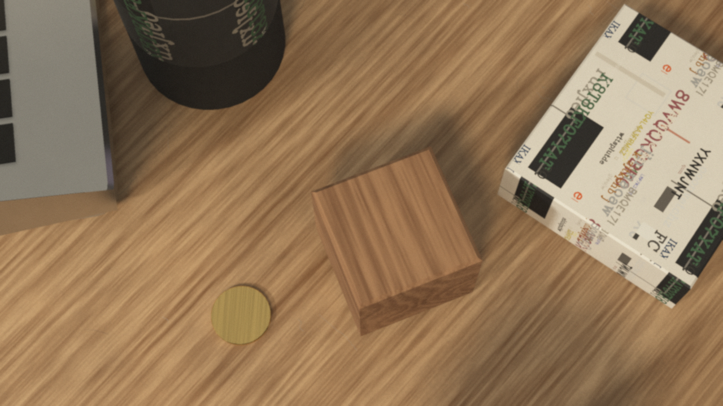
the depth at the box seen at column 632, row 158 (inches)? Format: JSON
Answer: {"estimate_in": 17.3}
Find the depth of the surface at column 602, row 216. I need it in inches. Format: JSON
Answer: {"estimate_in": 17}
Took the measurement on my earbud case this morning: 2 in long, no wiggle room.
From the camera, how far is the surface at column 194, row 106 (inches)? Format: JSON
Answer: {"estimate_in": 18.8}
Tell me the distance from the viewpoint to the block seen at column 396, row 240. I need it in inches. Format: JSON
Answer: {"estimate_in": 16.3}
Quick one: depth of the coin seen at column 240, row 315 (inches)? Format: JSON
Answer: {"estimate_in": 17.7}
